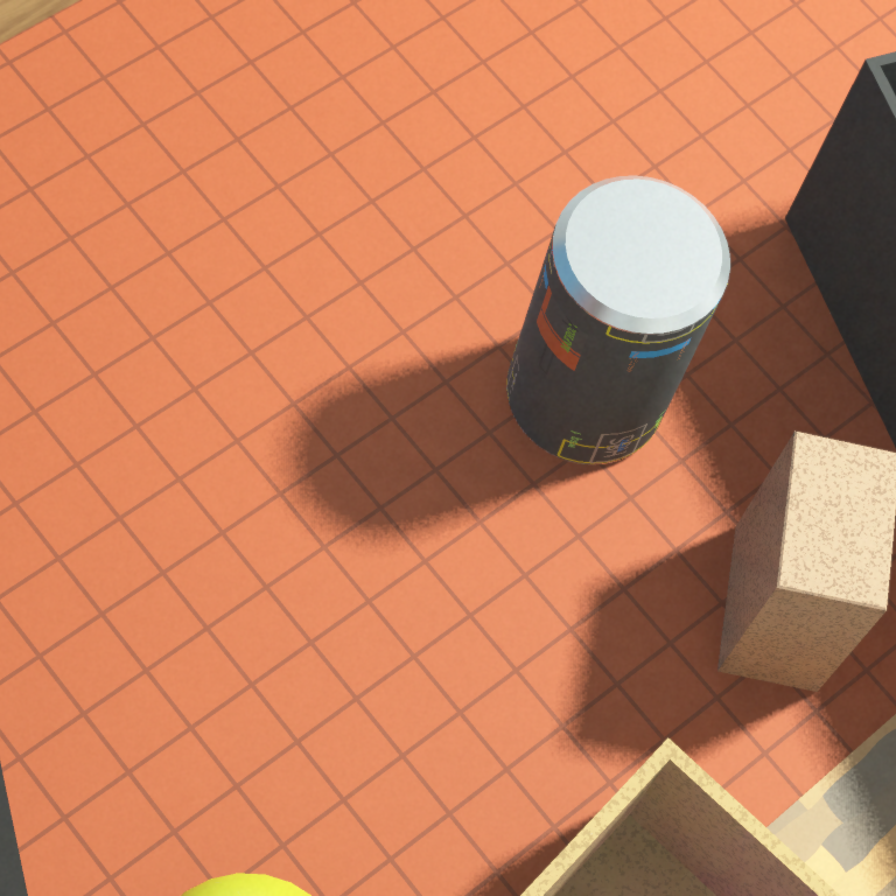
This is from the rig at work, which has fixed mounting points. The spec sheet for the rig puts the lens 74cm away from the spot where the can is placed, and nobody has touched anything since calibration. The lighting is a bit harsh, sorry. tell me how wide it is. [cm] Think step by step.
Depth = 74.0 cm (given)
Endpoints: (536, 283), (691, 357)
Apparent size = sqrt((691 - 536)^2 + (357 - 283)^2) = 172 px
Focal length ≈ 2190 px
True size = depth * apparent size / focal length = 74.0 * 172 / 2190 = 5.8 cm
